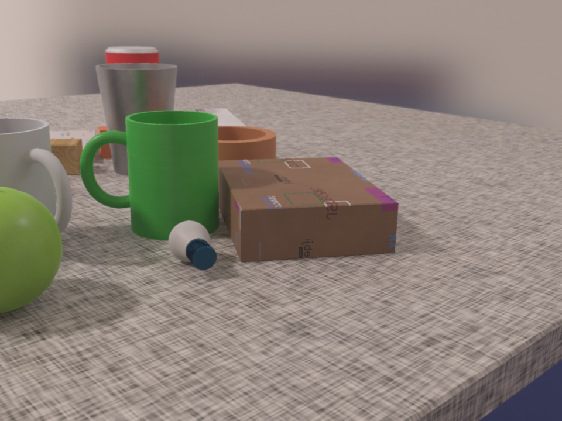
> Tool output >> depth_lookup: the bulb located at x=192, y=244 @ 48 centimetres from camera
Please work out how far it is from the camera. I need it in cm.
The answer is 48 centimetres.
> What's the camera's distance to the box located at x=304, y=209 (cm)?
The camera is 50.8 centimetres from the box located at x=304, y=209.
